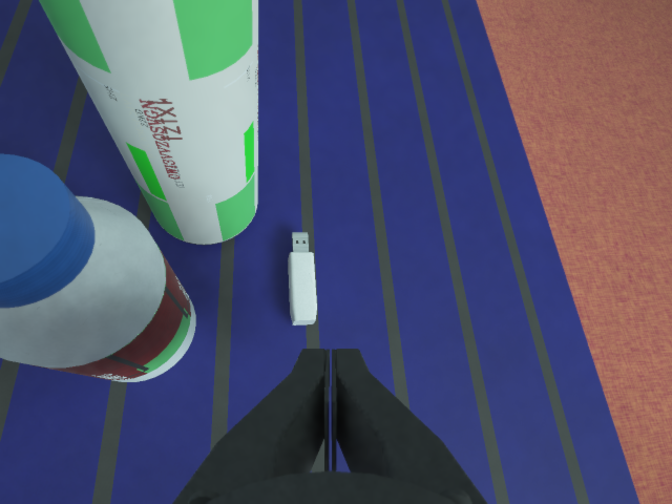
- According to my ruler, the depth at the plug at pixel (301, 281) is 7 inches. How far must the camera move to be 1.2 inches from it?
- 5.8 inches
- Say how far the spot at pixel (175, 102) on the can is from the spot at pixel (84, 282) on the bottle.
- 2.1 inches
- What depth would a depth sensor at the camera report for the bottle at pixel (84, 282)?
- 3.4 inches
